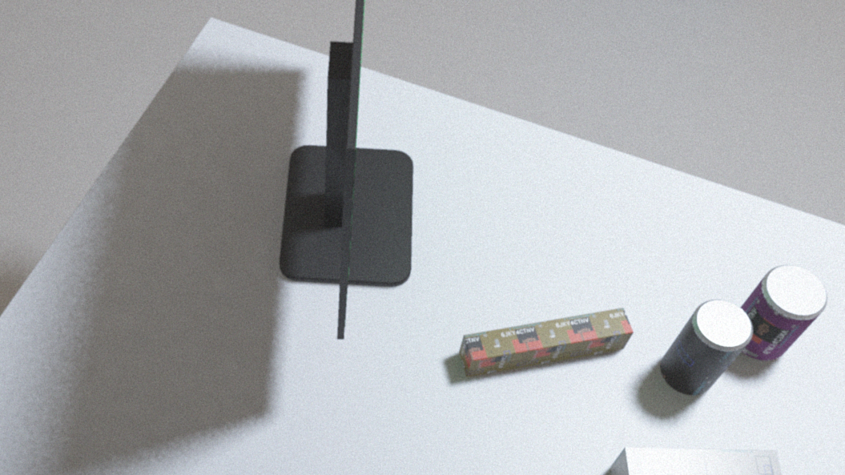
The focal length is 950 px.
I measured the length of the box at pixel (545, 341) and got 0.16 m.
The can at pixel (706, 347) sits 0.81 m from the camera.
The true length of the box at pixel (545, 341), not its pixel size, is 0.16 m.
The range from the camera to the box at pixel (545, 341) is 0.87 m.
